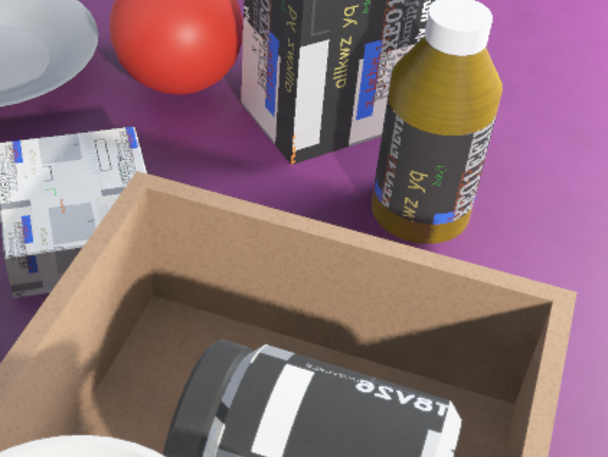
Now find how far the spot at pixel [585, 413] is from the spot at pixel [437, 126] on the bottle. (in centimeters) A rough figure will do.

15 cm

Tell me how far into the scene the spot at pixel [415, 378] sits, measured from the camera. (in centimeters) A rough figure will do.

46 cm

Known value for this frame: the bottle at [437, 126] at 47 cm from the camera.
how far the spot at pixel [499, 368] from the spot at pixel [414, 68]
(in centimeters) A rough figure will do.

15 cm

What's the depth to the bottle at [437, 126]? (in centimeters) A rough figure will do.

47 cm

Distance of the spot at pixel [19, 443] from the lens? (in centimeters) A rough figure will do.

37 cm

